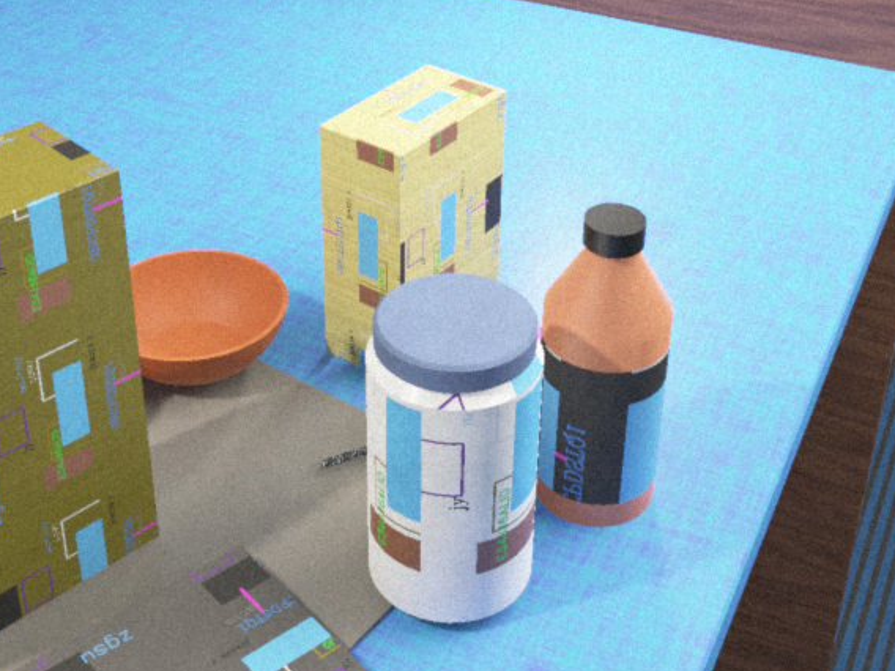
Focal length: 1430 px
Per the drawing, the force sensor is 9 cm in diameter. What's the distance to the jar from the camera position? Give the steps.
Real size ≈ 16.2 cm
Endpoints: (454, 273), (454, 621)
Size in pixels = 621 − 273 = 348 px
Distance = focal length × real size ÷ size in pixels = 1430 × 16.2 ÷ 348 = 66.6 cm
